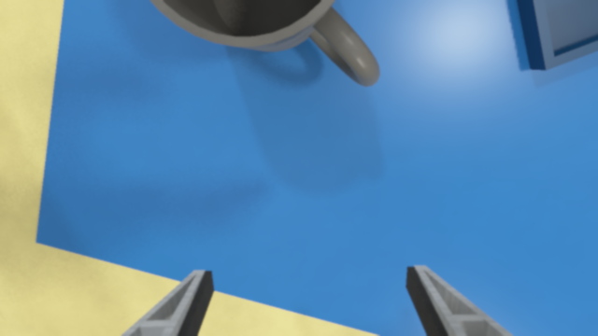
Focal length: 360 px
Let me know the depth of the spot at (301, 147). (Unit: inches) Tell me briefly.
The z-distance from the camera to the spot at (301, 147) is 9.5 inches.
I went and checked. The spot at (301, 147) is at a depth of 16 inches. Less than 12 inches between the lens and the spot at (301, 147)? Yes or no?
No.
